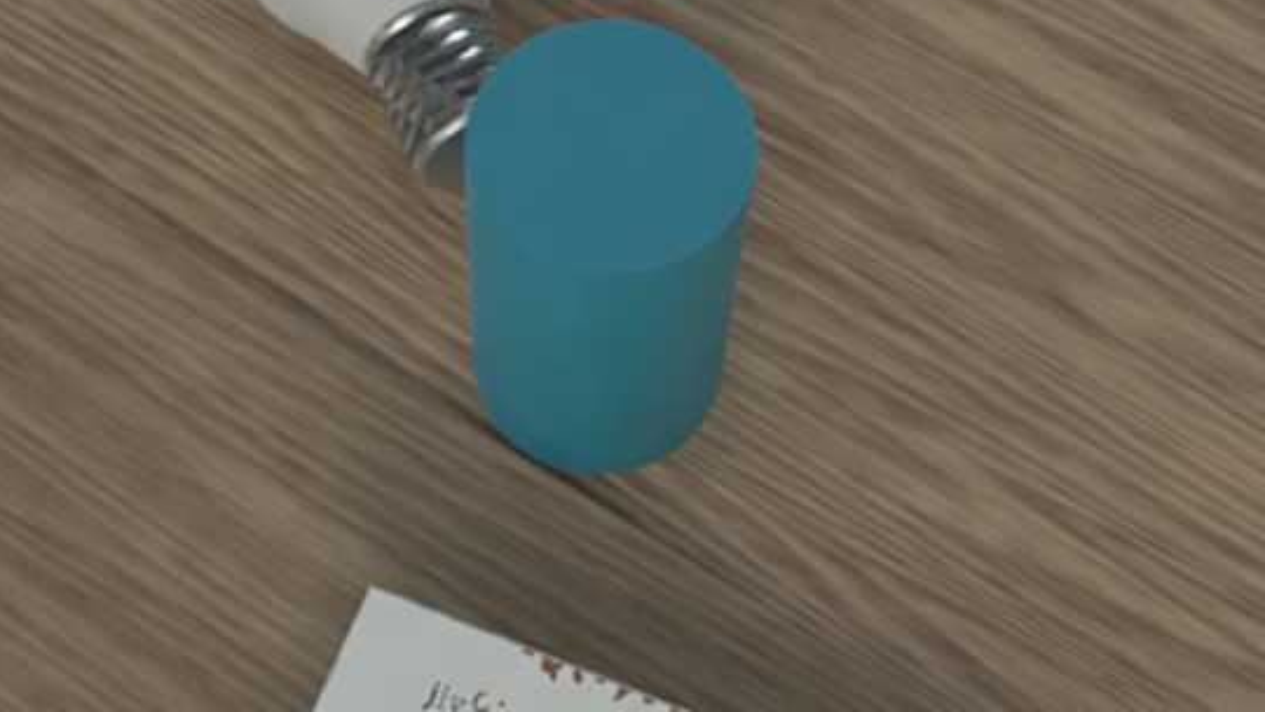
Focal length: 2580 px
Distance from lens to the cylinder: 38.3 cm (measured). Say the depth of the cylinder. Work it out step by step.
Distance = 38.3 cm (as stated)
No estimate is needed, so the answer is 38.3 cm.
